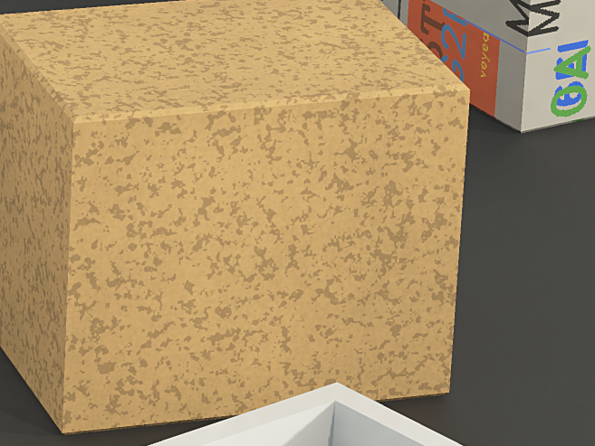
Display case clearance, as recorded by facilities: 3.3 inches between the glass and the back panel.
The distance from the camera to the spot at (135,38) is 33 inches.
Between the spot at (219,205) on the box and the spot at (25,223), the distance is 1.4 inches.
